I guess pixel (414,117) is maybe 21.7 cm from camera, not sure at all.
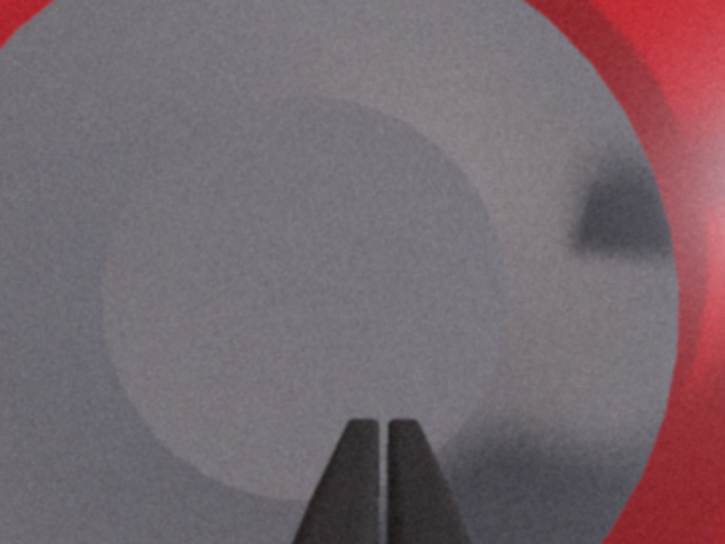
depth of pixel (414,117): 19.1 cm
